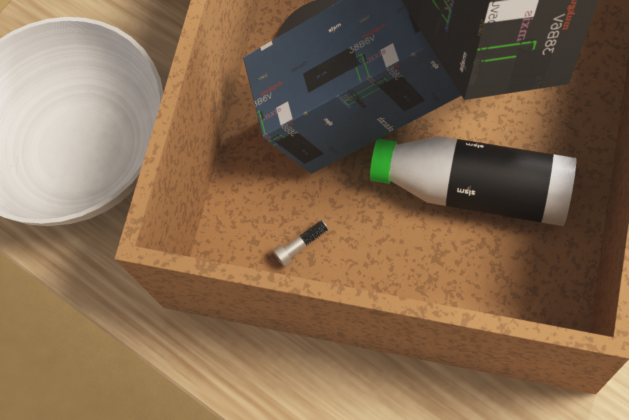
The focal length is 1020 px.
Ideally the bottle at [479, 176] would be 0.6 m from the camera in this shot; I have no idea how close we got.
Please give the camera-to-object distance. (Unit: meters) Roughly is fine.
Maybe 0.68 m.
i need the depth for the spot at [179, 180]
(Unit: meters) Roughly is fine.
Roughly 0.67 m.
